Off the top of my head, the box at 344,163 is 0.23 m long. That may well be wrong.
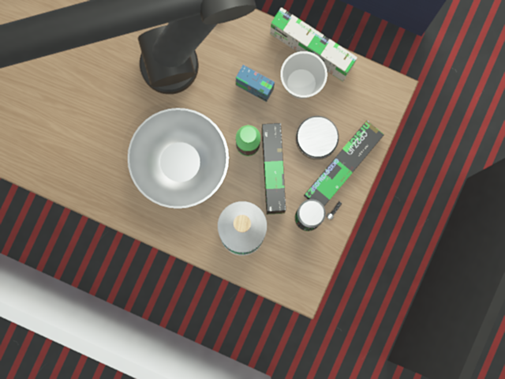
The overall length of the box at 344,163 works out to 0.19 m.
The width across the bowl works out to 0.19 m.
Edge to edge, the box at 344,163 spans 0.04 m.
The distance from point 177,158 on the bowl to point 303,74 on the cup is 0.3 m.
